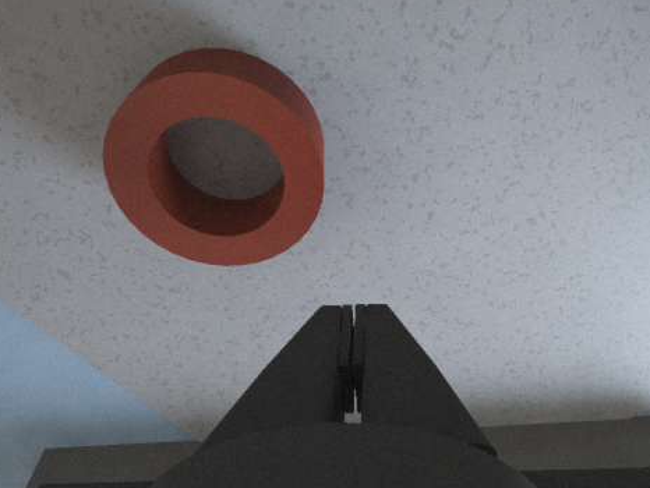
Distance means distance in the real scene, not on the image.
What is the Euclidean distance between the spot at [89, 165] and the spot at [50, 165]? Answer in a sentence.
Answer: The straight-line distance between the spot at [89, 165] and the spot at [50, 165] is 10 mm.
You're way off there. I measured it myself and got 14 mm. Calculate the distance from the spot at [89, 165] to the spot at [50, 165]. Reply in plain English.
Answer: Straight-line distance, the spot at [89, 165] to the spot at [50, 165]: 14 mm.
